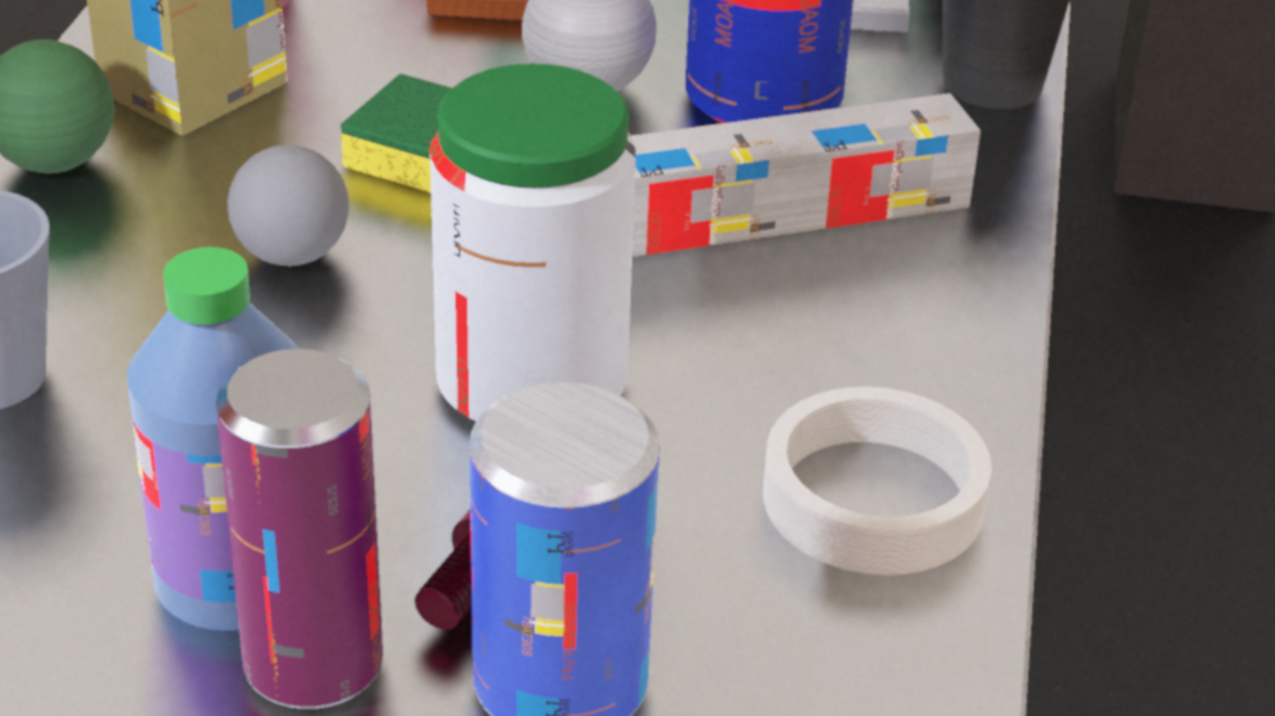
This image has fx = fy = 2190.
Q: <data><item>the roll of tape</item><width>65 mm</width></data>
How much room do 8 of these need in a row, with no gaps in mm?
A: 520 mm
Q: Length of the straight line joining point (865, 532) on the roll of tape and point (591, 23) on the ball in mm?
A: 269 mm
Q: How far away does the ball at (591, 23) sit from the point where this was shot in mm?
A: 825 mm
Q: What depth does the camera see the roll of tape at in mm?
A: 632 mm
